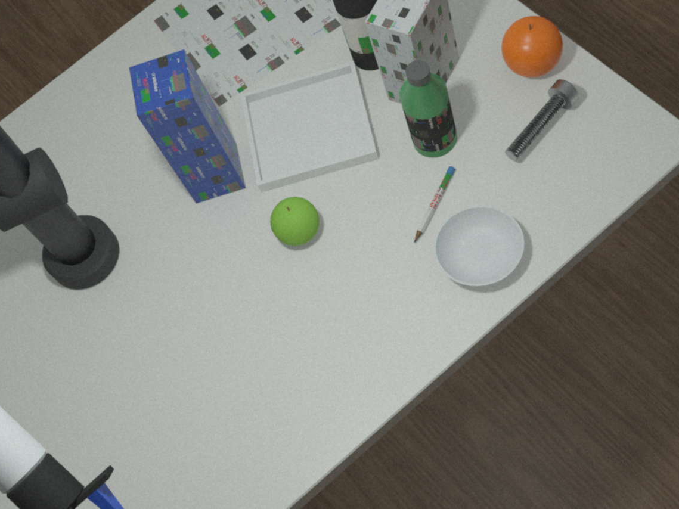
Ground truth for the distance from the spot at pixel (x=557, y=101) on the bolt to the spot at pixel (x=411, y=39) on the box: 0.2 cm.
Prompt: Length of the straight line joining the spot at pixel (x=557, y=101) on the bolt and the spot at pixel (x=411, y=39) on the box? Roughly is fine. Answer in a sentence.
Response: Roughly 0.2 m. The 0.2 cm figure must have the wrong number or unit.

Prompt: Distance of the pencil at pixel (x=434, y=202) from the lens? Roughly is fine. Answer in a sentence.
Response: The pencil at pixel (x=434, y=202) sits about 1.4 m away.

